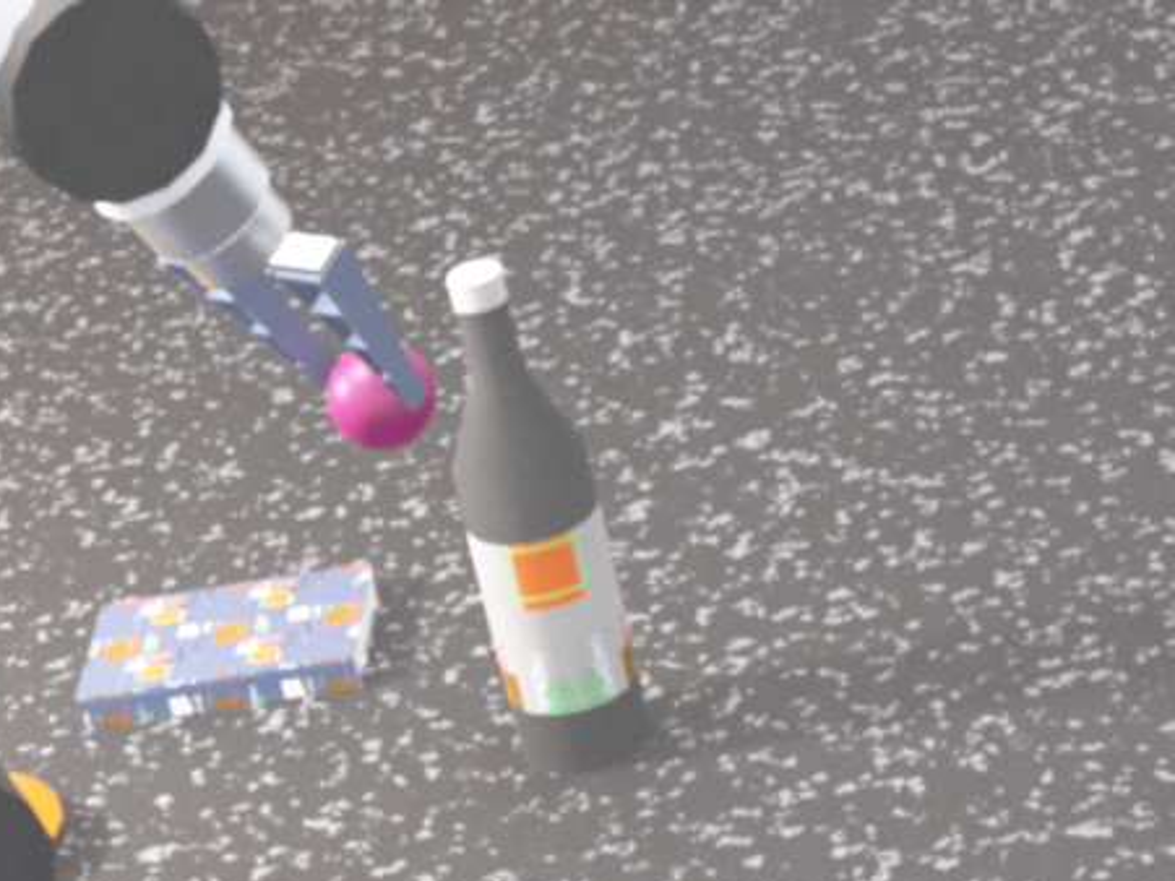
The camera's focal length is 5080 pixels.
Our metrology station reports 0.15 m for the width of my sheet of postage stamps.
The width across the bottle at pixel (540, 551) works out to 0.07 m.
